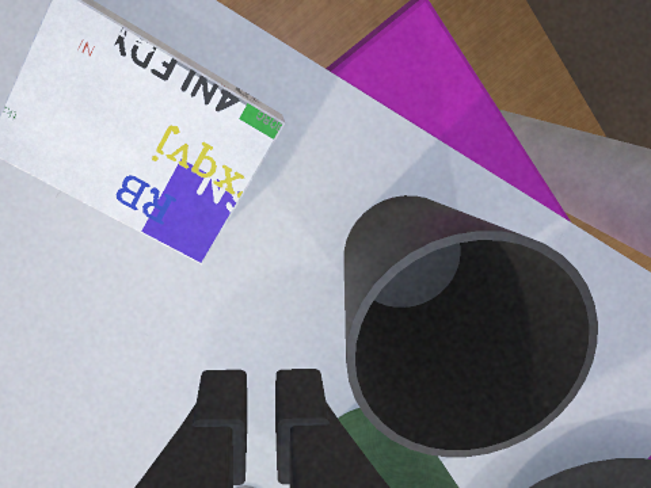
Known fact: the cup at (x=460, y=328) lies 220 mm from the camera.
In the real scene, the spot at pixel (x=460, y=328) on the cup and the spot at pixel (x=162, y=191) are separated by 118 mm, point to point.
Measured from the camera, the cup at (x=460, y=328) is 220 mm away.
